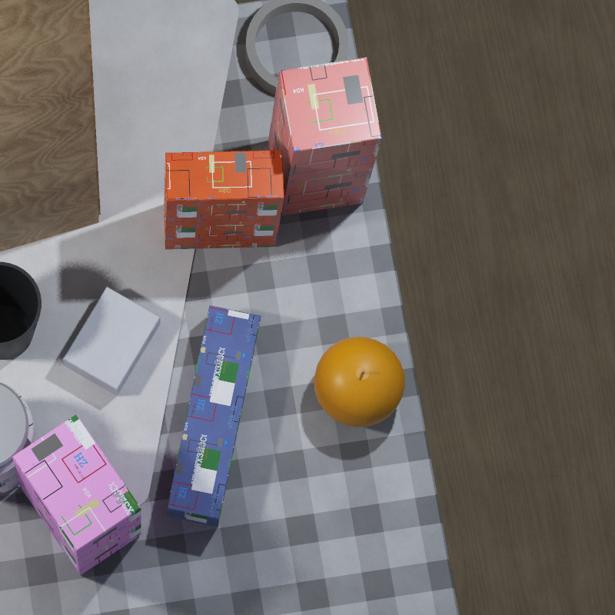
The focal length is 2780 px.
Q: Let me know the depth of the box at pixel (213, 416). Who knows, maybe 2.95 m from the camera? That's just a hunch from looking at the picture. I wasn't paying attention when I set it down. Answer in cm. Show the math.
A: Actual size: about 18.9 cm
Endpoints: (191, 520), (235, 310)
Size in pixels = sqrt((235 - 191)^2 + (520 - 310)^2) = 215 px
Distance from the camera = focal length * actual size / size in pixels = 2780 * 18.9 / 215 = 244.4 cm
